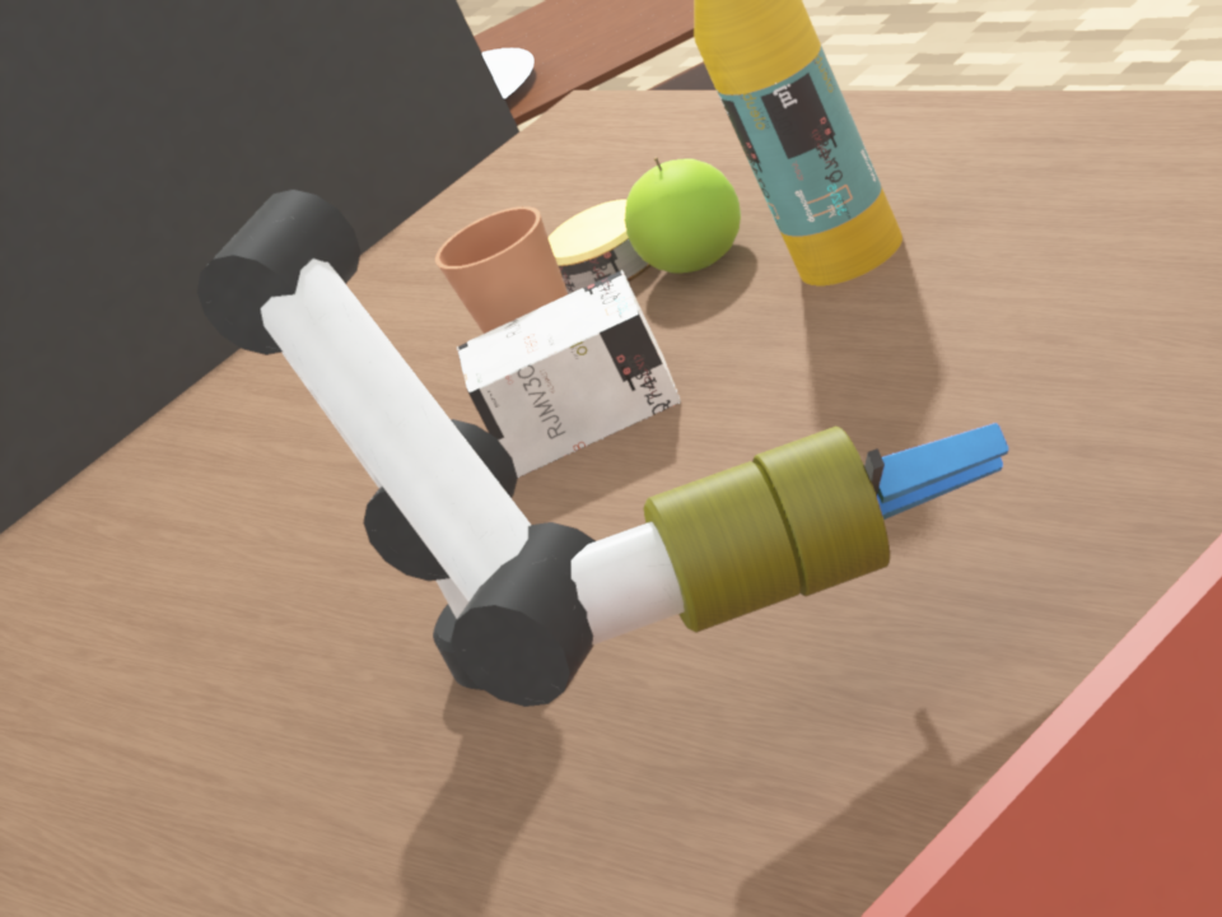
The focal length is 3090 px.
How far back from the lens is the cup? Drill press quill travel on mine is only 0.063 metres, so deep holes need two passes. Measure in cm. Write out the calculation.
Actual size ~ 7.2 cm
Edges: (454, 289), (550, 245)
Apparent size = sqrt((550 - 454)**2 + (289 - 245)**2) = 106 px
Distance = focal length * actual size / apparent size = 3090 * 7.2 / 106 = 209.9 cm
